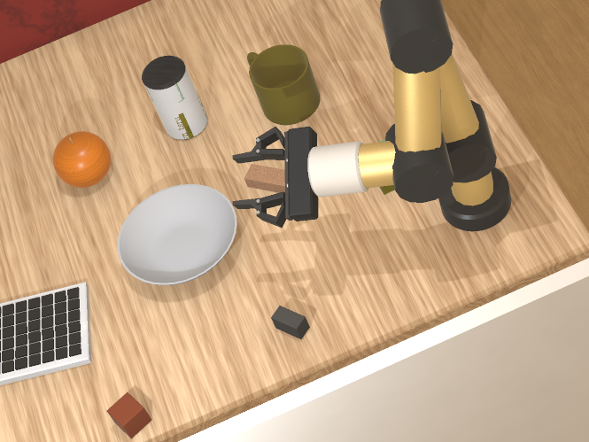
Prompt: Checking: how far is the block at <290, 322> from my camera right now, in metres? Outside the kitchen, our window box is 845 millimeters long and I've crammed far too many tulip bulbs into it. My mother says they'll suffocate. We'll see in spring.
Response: 1.8

